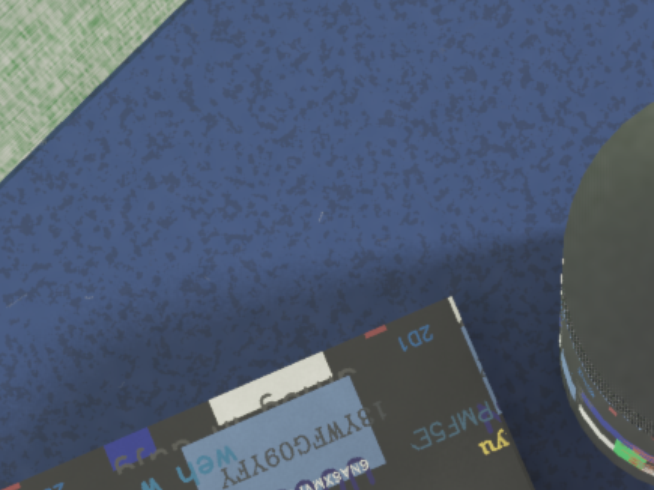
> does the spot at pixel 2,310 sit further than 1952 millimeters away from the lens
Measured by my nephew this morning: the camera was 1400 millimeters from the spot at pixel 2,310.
No
